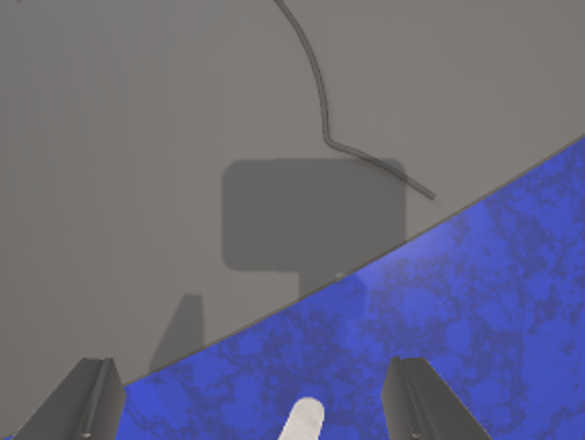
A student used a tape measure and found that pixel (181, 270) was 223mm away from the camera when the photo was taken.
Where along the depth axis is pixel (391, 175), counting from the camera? Approx. 204mm.
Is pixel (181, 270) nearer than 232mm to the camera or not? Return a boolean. True
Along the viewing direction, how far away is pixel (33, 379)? Approx. 244mm.
